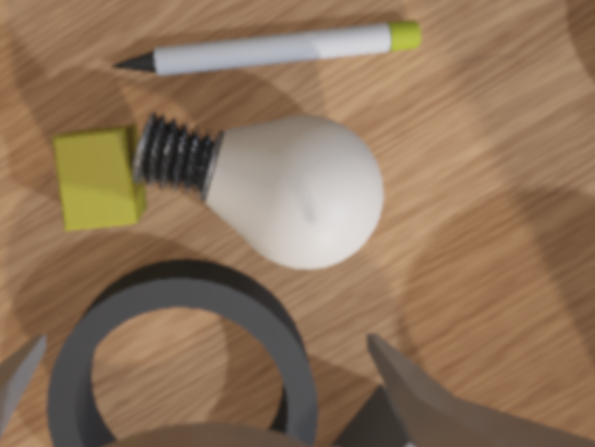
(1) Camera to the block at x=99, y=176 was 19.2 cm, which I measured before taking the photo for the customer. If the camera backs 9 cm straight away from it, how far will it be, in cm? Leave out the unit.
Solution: 28.2
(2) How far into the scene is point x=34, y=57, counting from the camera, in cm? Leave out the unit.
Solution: 20.6
